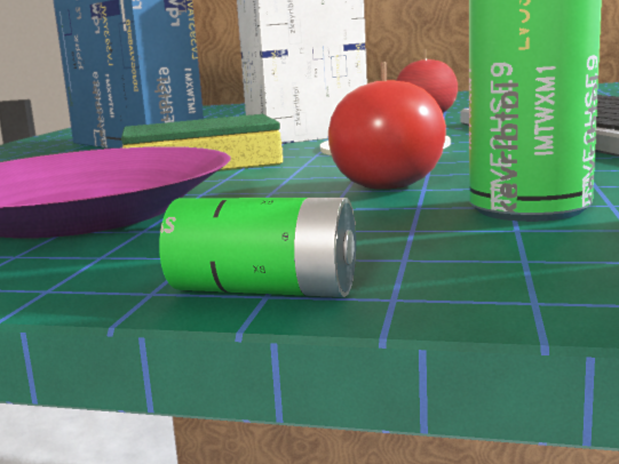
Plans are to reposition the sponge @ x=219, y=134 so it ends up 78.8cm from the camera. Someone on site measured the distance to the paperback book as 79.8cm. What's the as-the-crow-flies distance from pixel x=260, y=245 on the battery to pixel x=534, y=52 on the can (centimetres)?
14.9cm
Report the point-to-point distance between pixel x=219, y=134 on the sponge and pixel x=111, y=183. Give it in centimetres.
8.6cm
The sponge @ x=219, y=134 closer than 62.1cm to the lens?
Yes
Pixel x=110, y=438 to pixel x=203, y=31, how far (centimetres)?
91.7cm
